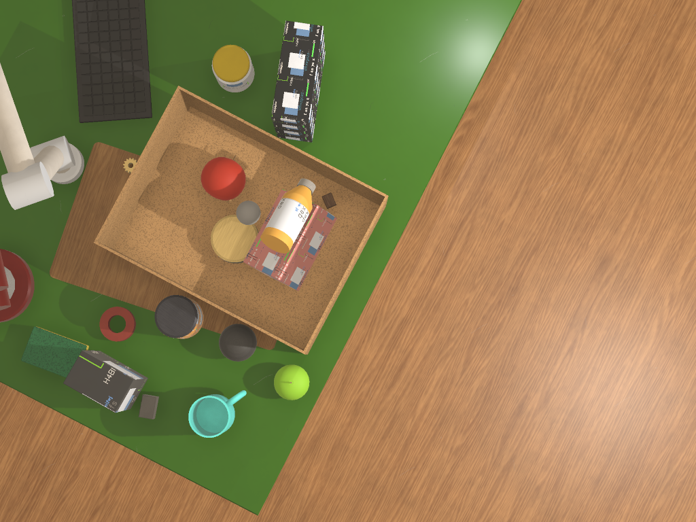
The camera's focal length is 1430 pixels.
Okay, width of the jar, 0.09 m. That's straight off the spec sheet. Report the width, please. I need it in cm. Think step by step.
Real span ≈ 9.0 cm (as stated)
Answer: 9.0 cm
